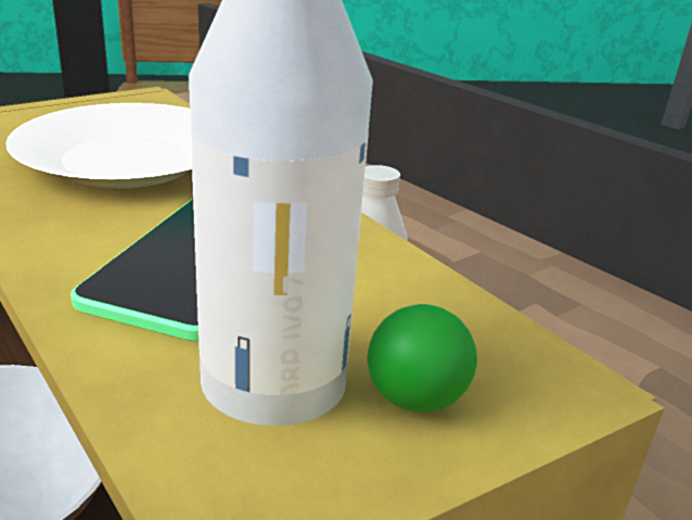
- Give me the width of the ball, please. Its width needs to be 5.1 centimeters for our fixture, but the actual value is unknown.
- 4.1 centimeters
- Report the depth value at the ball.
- 28.5 centimeters
